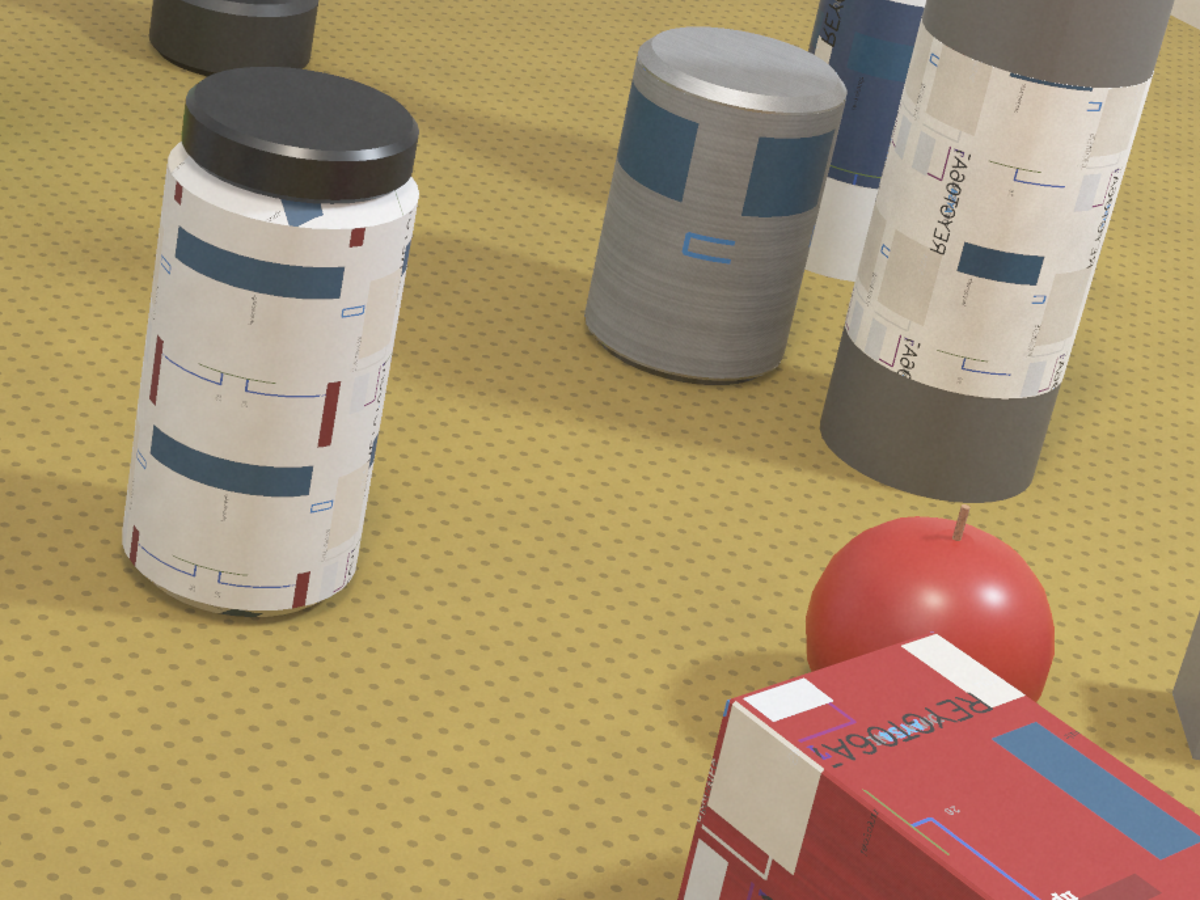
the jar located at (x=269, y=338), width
2.6 inches
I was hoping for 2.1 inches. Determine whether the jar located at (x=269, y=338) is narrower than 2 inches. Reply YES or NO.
NO
